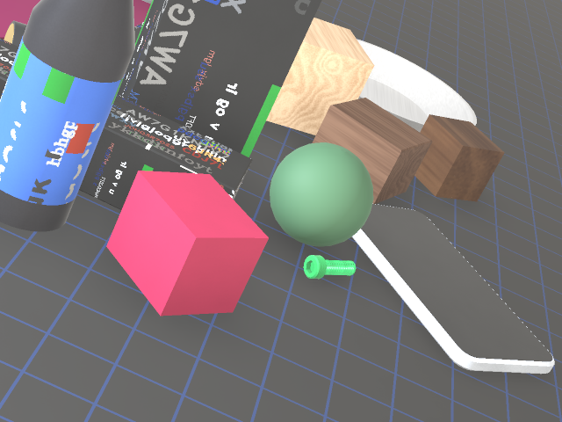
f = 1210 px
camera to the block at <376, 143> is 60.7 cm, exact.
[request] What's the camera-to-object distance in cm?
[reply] 60.7
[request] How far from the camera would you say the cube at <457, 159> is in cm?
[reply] 65.2
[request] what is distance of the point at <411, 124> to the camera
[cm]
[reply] 70.9
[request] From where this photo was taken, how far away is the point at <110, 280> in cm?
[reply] 45
